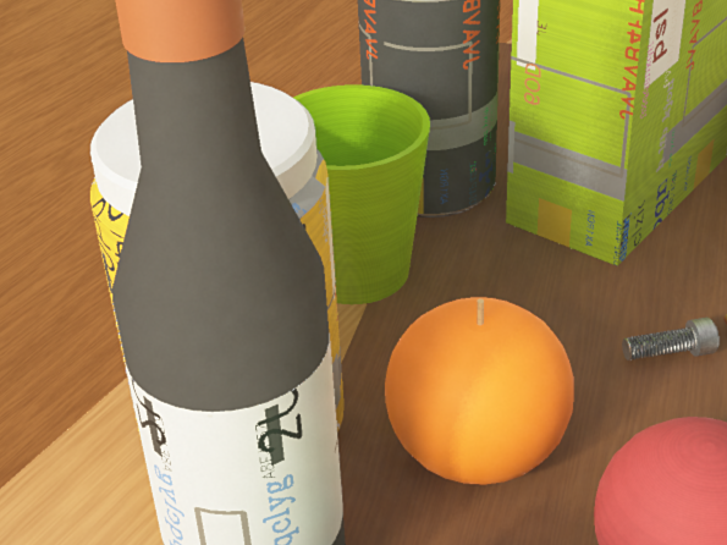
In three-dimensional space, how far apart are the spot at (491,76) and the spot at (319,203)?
Straight line: 7.4 inches.
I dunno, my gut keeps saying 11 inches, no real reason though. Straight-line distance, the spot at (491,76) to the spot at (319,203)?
About 7.4 inches, straight-line.
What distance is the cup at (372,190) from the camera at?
Around 20.2 inches.
